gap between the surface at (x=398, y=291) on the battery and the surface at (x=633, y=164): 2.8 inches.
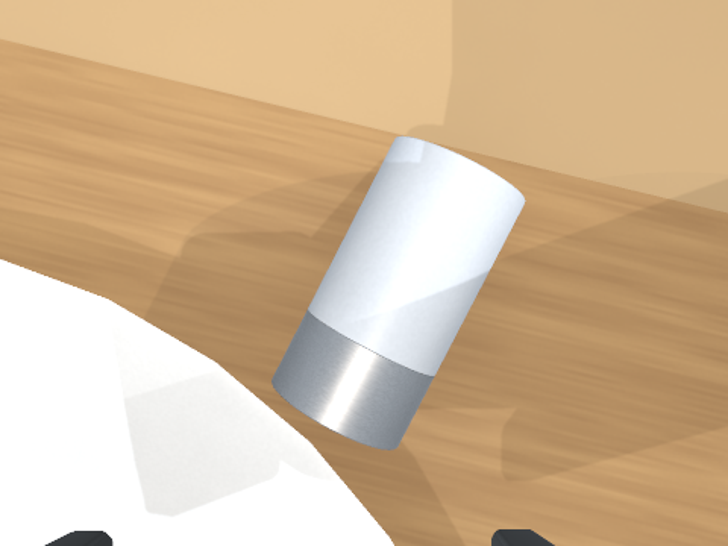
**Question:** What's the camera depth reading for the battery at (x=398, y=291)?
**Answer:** approx. 5 inches

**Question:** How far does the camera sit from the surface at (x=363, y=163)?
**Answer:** approx. 6.2 inches

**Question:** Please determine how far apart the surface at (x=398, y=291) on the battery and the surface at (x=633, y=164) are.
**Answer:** 2.8 inches

